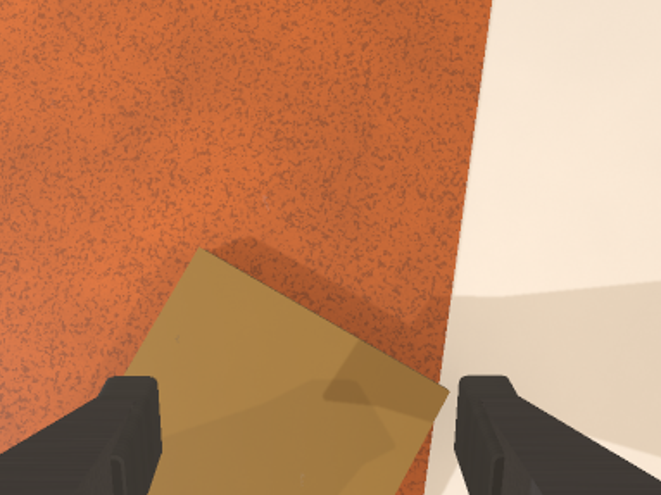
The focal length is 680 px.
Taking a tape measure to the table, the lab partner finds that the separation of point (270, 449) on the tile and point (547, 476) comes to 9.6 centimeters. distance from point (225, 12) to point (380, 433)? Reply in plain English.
Straight line: 14.3 centimeters.
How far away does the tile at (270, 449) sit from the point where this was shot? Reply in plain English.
The depth is 19.6 centimeters.
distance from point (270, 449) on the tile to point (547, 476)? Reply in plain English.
It comes to 9.6 centimeters.
